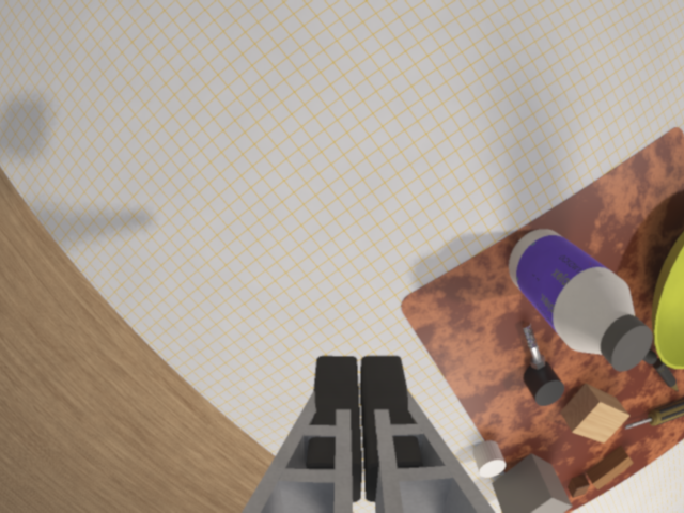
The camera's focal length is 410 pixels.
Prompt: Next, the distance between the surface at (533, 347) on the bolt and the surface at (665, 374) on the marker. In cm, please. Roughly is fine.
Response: about 20 cm

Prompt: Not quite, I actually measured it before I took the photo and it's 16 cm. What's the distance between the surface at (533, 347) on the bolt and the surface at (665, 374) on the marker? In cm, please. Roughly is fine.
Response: 16 cm

